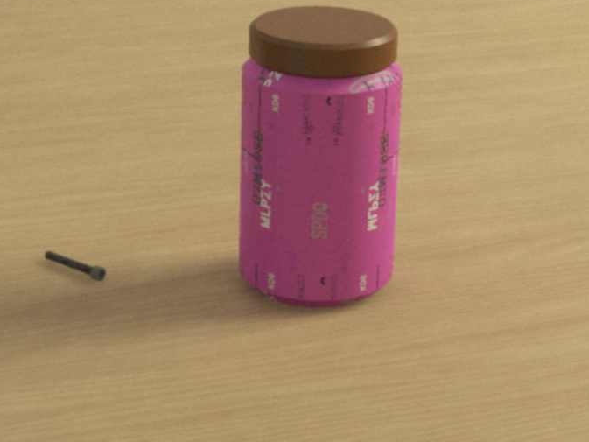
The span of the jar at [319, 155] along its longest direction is 13 centimetres.
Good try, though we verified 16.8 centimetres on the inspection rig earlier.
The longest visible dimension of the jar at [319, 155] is 16.8 centimetres.
